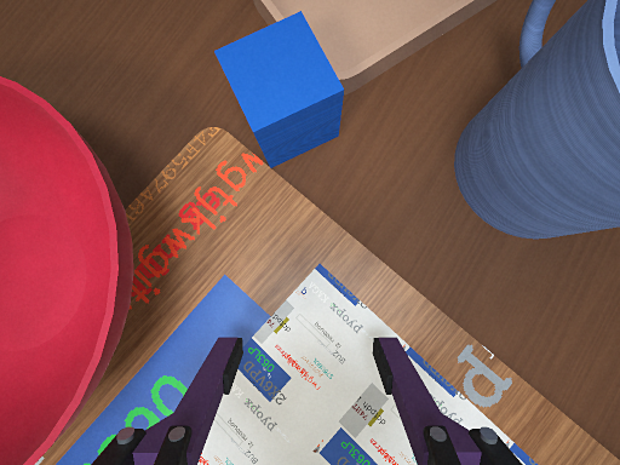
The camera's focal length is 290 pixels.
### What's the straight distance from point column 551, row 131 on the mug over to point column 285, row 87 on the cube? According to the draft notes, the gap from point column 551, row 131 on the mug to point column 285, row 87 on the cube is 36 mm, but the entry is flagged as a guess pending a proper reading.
105 mm

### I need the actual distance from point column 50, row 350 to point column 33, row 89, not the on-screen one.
167 mm

